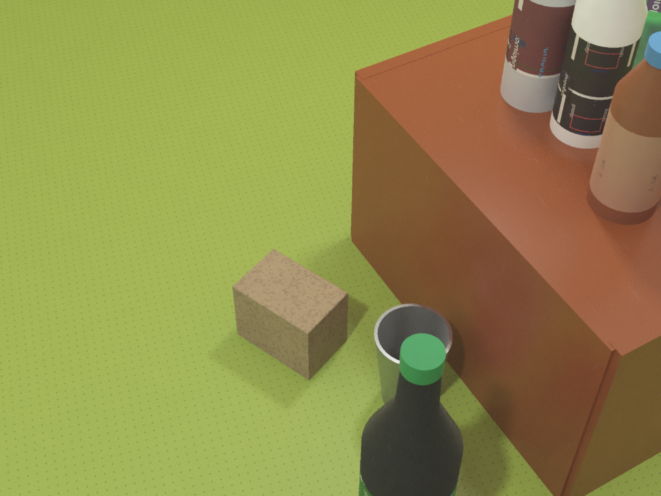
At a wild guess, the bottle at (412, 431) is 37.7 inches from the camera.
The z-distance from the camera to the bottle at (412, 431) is 27.5 inches.
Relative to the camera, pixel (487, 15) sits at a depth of 56 inches.
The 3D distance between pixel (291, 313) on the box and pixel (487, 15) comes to 25.9 inches.
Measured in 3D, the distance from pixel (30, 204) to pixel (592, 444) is 27.3 inches.
